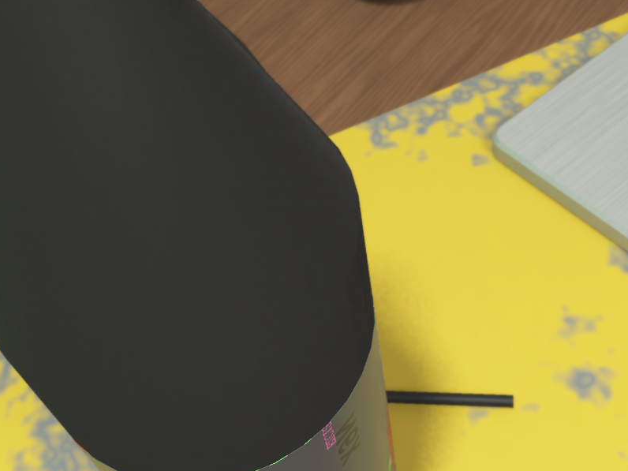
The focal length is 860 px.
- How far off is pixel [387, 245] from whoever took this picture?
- 389 mm
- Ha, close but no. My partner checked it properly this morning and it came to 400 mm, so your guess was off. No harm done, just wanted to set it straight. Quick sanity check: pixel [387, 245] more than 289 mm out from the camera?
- yes
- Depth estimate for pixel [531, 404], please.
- 343 mm
